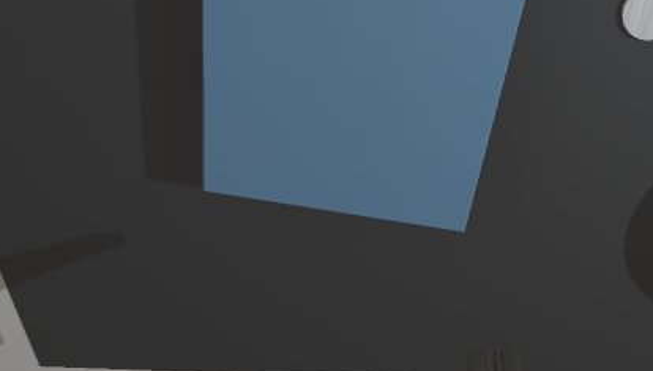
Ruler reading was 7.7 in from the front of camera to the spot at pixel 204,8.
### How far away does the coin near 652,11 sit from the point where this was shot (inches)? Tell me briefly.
The depth is 7.4 in.

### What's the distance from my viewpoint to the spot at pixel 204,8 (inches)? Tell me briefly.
That's 7.7 in.

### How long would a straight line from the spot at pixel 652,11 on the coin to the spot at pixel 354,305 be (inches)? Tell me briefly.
Straight line: 7.7 in.

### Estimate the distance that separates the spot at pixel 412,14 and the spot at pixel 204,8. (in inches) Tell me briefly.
It comes to 2.7 in.

